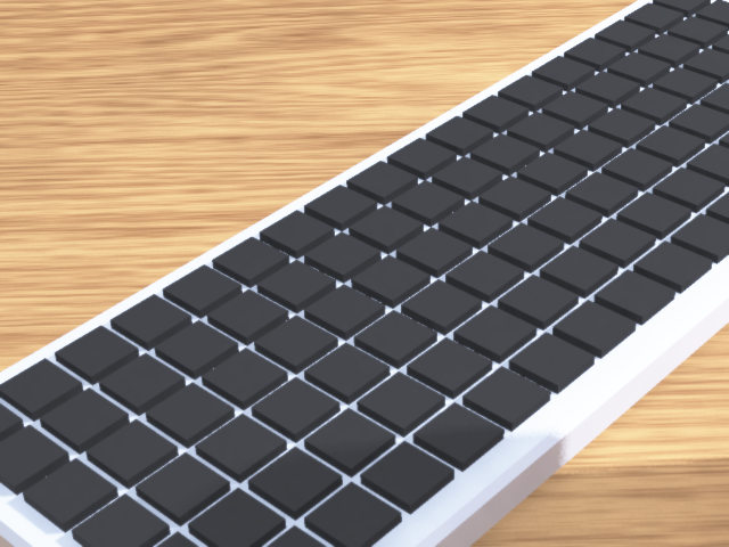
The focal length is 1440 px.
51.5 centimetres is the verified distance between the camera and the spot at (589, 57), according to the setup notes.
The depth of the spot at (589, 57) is 51.5 centimetres.
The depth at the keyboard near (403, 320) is 39.2 centimetres.
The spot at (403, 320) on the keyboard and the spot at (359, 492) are 6.7 centimetres apart.
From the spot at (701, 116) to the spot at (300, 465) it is 20.7 centimetres.
